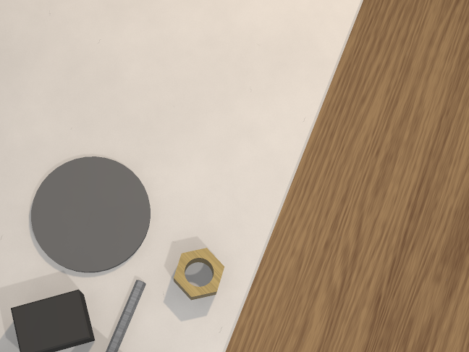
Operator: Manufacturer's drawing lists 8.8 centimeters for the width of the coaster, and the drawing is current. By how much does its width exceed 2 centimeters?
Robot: It works out to 6.8 centimeters.
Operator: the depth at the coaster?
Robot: The camera is 48.2 centimeters from the coaster.
